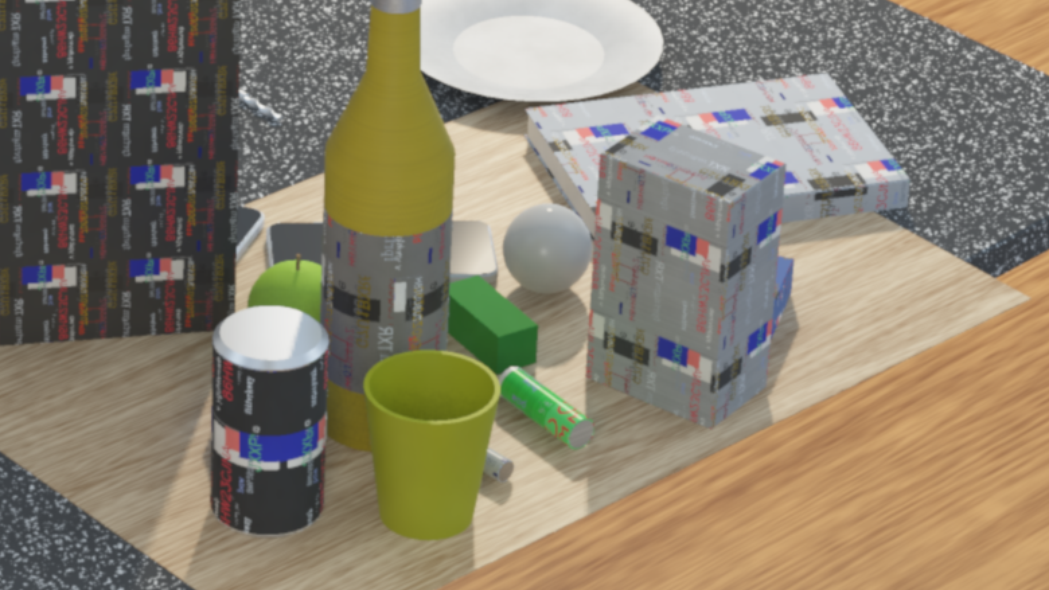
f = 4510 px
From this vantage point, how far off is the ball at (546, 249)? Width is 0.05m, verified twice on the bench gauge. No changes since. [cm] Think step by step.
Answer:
Real size = 5.0 cm, as given
Edge pixels: (503, 249), (591, 249)
Size in pixels = 591 - 503 = 88 px
Depth = focal length · real size / size in pixels = 4510 · 5.0 / 88 = 256.2 cm
